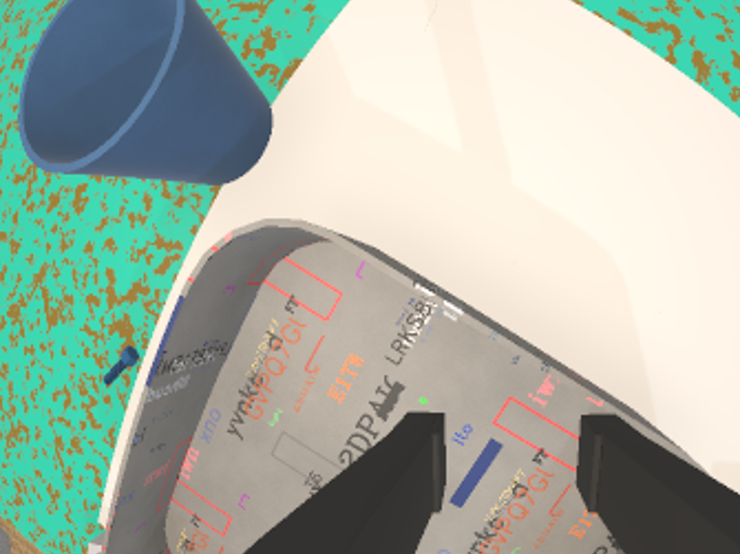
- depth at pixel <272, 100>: 23.6 cm.
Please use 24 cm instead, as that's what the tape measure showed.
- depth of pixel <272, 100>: 24 cm.
